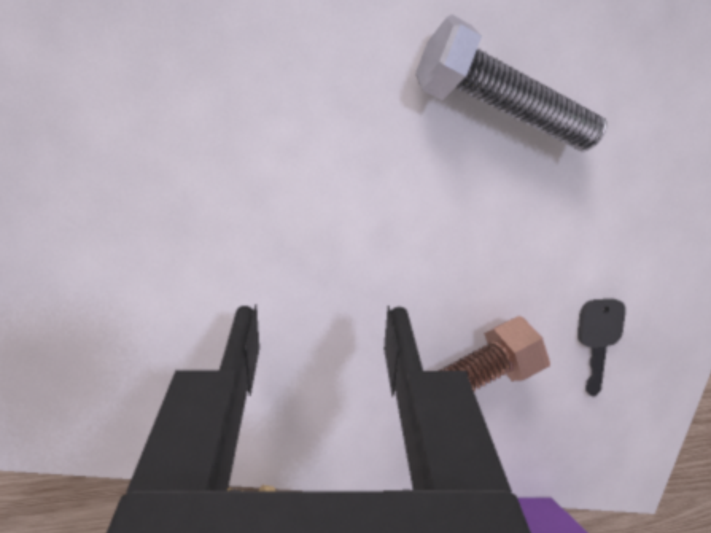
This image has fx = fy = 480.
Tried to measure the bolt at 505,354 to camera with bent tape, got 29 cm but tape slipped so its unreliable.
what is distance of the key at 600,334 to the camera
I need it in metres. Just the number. 0.243
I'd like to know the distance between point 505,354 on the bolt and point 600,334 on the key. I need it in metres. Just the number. 0.064
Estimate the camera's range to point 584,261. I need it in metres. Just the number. 0.236
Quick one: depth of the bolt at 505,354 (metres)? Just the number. 0.213
